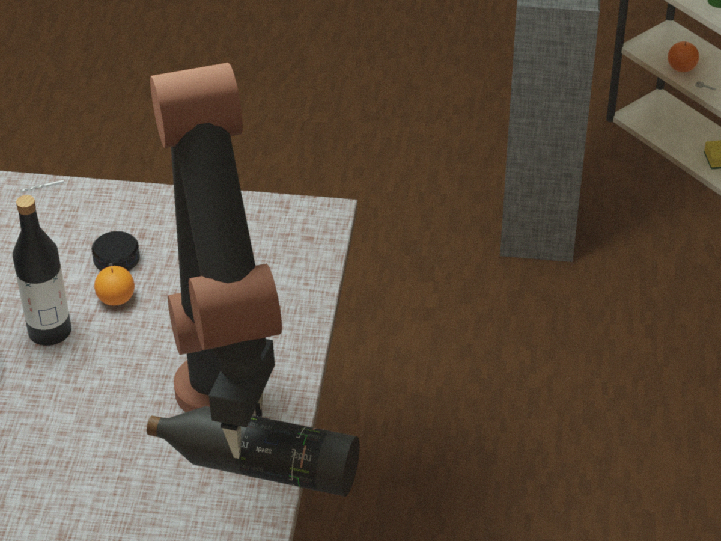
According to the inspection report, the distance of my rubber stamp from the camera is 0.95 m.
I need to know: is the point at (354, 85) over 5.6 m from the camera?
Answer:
no
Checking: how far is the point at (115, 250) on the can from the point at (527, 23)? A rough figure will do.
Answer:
approx. 1.2 m
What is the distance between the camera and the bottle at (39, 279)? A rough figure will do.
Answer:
approx. 2.9 m
